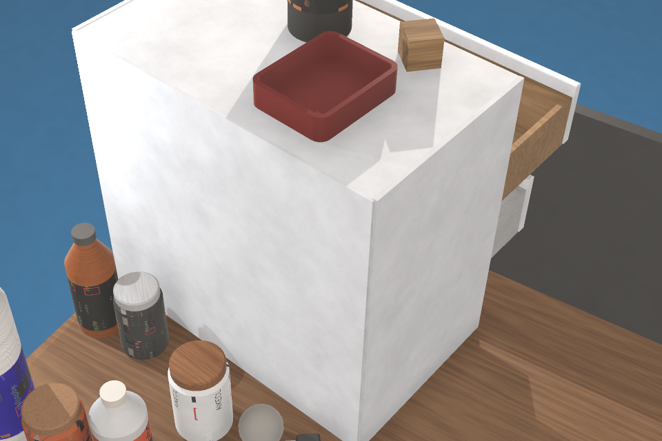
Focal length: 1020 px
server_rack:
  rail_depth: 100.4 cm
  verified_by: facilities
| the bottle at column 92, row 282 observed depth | 132.9 cm |
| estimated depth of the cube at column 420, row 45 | 111.8 cm |
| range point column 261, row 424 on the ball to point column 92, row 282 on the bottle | 29.4 cm |
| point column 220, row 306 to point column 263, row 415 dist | 15.6 cm |
